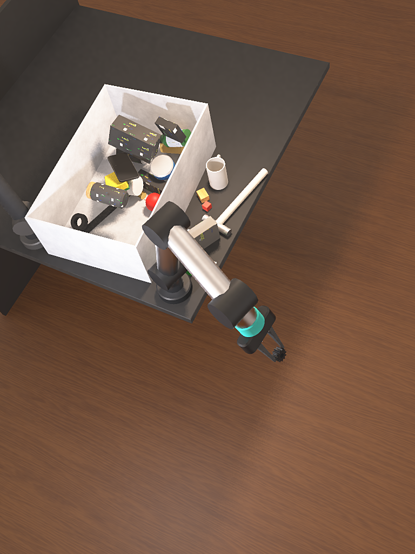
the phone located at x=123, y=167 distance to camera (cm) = 222
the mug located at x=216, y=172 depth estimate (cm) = 223
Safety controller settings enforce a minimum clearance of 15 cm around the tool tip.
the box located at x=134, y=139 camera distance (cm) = 222
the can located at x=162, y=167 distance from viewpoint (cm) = 228
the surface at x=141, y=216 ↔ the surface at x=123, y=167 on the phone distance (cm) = 18
